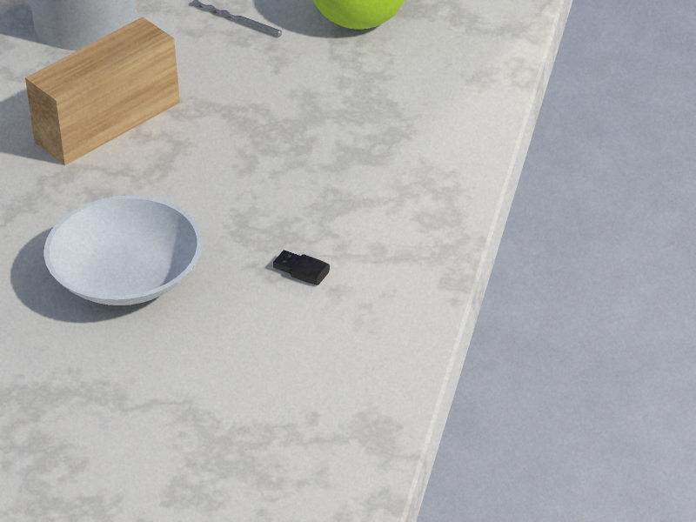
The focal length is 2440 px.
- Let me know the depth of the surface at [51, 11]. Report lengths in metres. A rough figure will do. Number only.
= 1.5
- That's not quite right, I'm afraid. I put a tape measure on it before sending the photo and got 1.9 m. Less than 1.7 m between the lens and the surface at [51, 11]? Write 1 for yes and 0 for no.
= 0
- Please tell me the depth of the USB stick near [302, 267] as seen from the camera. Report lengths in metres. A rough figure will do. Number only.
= 1.7
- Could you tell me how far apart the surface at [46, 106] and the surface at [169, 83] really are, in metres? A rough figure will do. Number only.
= 0.1
